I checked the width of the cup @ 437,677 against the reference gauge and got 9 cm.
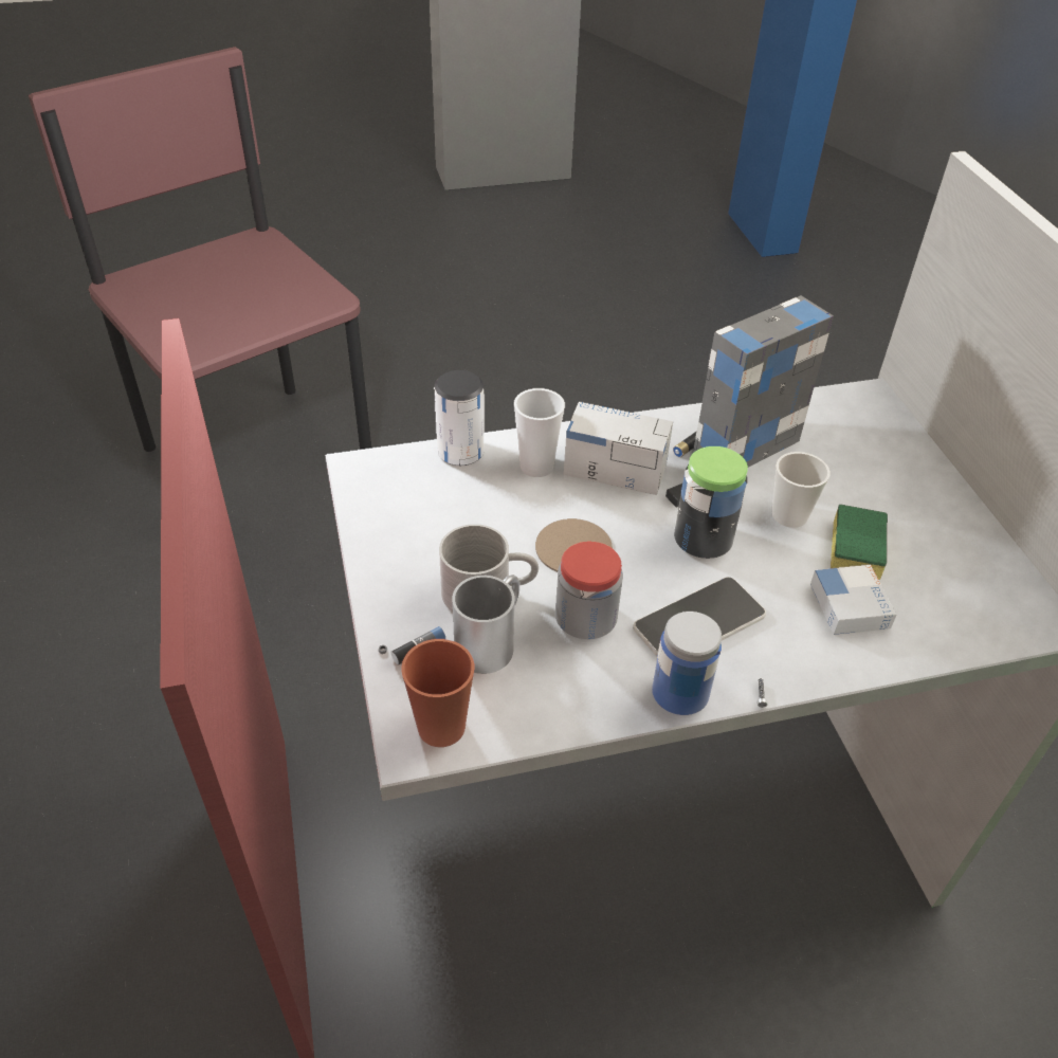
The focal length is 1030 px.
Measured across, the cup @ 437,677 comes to 9 cm.
